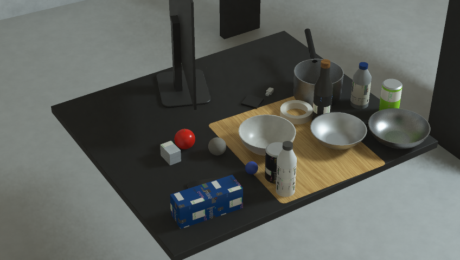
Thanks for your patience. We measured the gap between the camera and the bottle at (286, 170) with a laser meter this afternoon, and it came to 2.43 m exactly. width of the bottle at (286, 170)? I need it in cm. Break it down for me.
Depth ≈ 243.0 cm (as stated)
Edges: (276, 168), (295, 169)
Apparent size = √((295 − 276)² + (169 − 168)²) = 19 px
Focal length ≈ 840 px
Physical size = depth × apparent size ÷ focal length = 243.0 × 19 ÷ 840 = 5.5 cm
